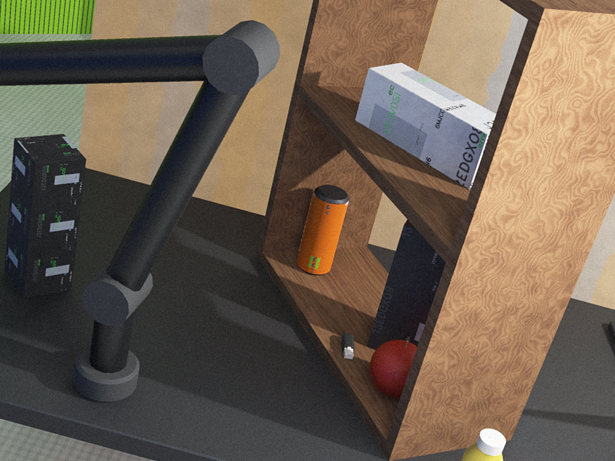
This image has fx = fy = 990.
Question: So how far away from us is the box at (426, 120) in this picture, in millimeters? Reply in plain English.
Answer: The distance between the lens and the box at (426, 120) is 1236 millimeters.

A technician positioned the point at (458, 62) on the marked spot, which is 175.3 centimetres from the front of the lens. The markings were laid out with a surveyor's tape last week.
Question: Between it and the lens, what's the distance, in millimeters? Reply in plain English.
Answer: The distance between the lens and the point at (458, 62) is 1753 millimeters.

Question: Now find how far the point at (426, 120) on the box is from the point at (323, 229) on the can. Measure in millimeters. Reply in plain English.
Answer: From the point at (323, 229) on the can to the point at (426, 120) on the box it is 289 millimeters.

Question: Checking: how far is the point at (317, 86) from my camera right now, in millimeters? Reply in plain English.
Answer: In camera coordinates, the point at (317, 86) has a depth of 1396 millimeters.

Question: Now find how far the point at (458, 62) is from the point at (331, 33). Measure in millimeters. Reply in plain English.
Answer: Straight-line distance, the point at (331, 33) to the point at (458, 62): 459 millimeters.

